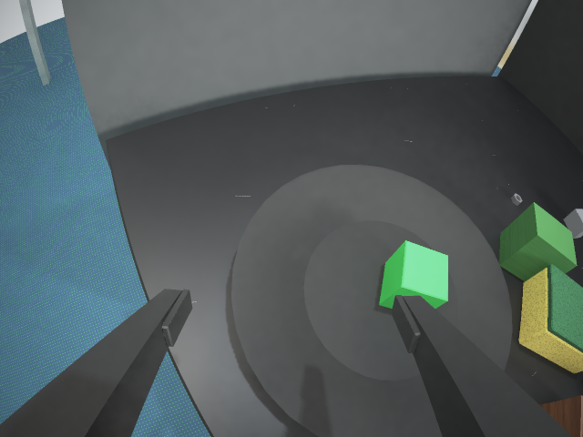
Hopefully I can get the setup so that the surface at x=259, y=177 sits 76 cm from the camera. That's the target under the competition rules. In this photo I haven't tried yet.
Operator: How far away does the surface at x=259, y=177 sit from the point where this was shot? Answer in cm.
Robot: 24.2 cm
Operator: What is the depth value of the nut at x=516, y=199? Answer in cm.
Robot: 28.2 cm
